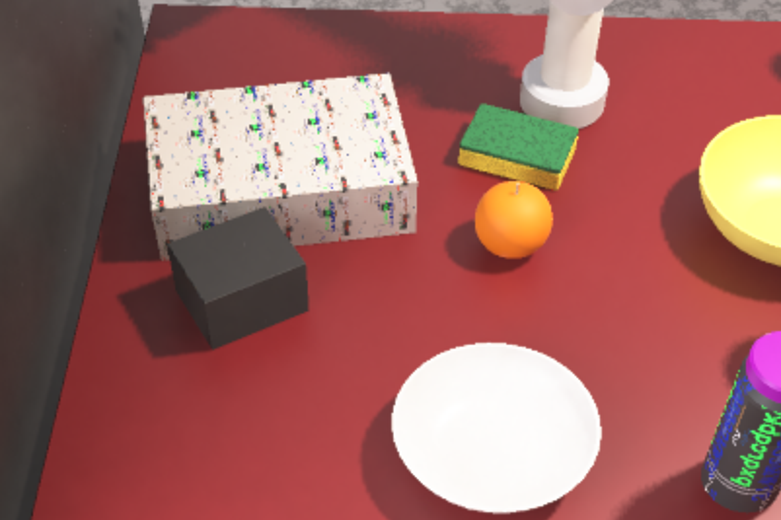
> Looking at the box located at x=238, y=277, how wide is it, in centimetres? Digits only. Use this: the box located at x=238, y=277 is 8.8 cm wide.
8.8
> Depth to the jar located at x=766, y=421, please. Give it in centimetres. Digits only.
71.4
